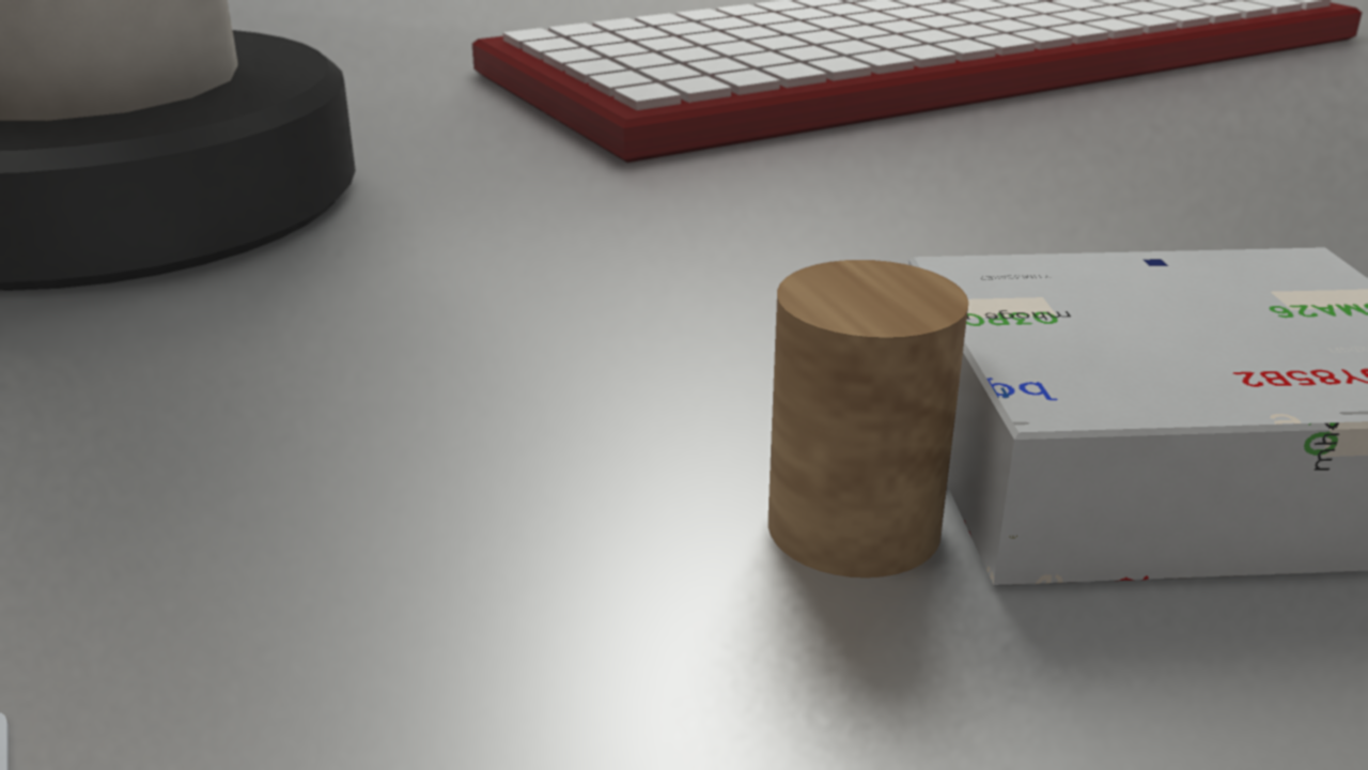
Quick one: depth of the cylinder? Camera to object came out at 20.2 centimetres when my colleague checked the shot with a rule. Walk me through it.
Depth = 20.2 cm (from the question)
There's nothing to calculate: the depth is 20.2 cm.
